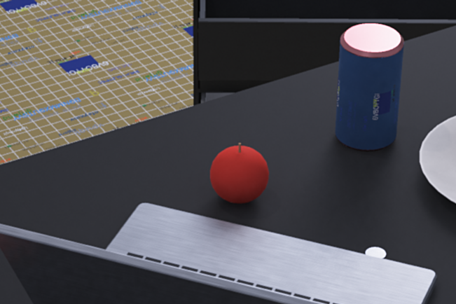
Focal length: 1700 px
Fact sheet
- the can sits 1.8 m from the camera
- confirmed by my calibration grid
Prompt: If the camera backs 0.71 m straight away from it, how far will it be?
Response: 2.51 m

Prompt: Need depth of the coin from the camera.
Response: approx. 1.71 m

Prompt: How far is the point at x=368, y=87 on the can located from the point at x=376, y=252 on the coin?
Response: approx. 0.2 m

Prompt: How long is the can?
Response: approx. 0.14 m

